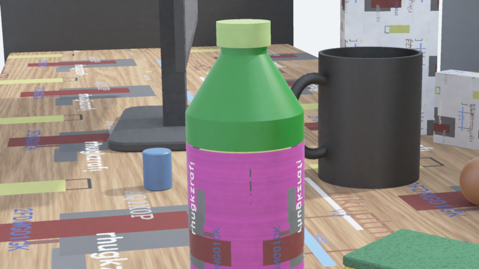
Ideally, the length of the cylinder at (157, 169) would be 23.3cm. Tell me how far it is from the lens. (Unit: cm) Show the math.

Physical size ≈ 3.7 cm
Edge pixels: (156, 147), (158, 191)
Apparent size = √((158 − 156)² + (191 − 147)²) = 44 px
Focal length ≈ 930 px
Depth = focal length × physical size ÷ apparent size = 930 × 3.7 ÷ 44 = 78.2 cm
